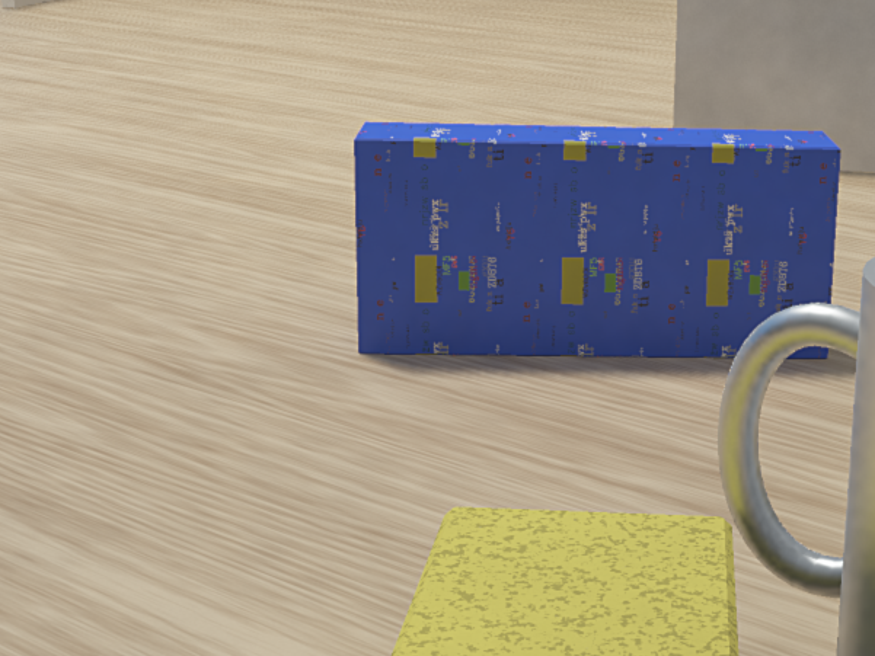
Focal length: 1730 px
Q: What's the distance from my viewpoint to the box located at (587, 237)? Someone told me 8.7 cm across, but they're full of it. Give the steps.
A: Real size ≈ 8.7 cm
Endpoints: (595, 355), (597, 127)
Size in the image = √((597 - 595)² + (355 - 127)²) = 228 px
Depth = focal length · real size / size in the image = 1730 · 8.7 / 228 = 66.0 cm
